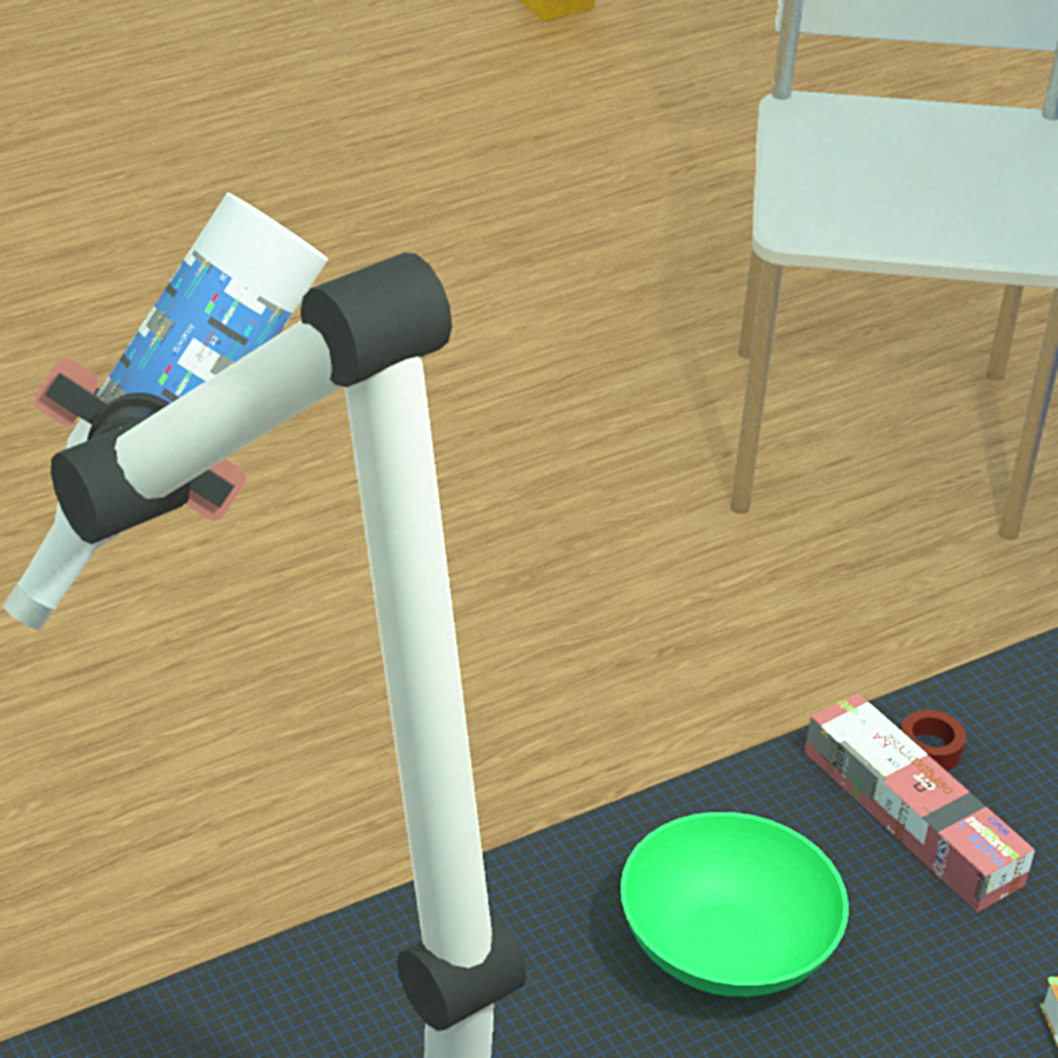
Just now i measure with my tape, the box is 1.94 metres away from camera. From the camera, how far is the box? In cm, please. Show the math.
Distance ≈ 194.0 cm (your figure)
So the depth is 194.0 cm.
